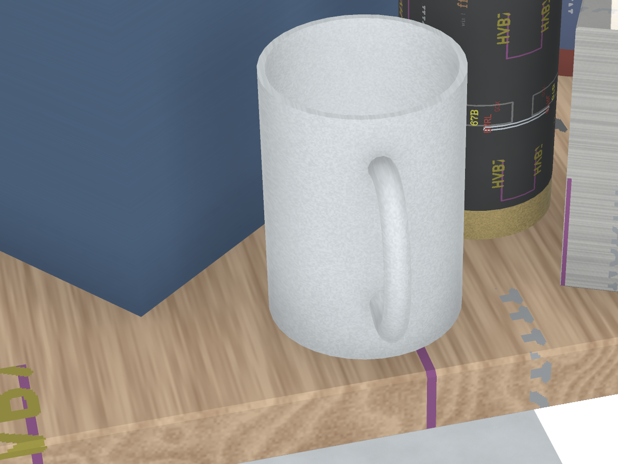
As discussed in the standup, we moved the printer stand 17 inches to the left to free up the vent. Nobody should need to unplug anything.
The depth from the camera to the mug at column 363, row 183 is 26.6 inches.
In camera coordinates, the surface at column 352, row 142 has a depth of 26.3 inches.
